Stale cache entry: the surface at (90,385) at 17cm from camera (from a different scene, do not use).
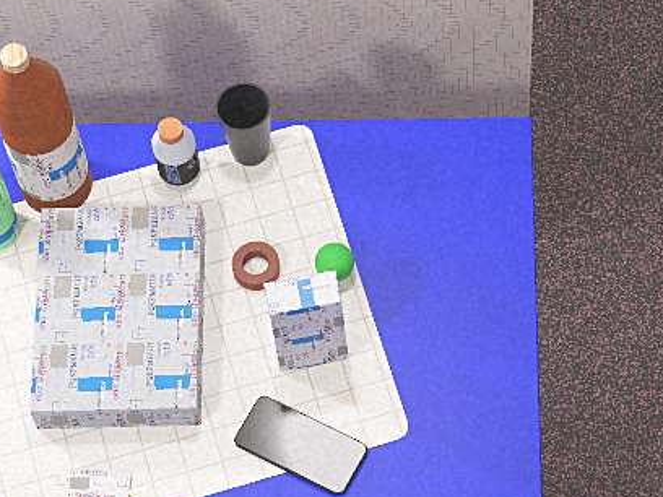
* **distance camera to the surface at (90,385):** 281cm
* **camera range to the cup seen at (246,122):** 299cm
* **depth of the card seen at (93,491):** 281cm
